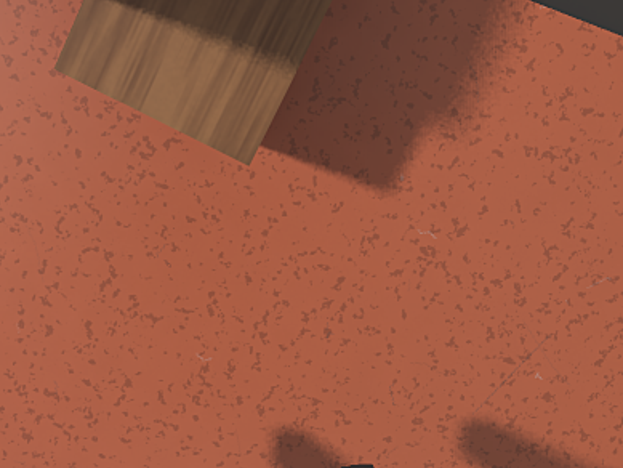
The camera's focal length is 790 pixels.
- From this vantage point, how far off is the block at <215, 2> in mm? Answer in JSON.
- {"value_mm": 114}
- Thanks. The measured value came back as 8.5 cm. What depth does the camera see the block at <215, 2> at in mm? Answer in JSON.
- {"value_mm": 85}
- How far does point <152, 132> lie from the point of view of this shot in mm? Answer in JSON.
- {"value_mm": 116}
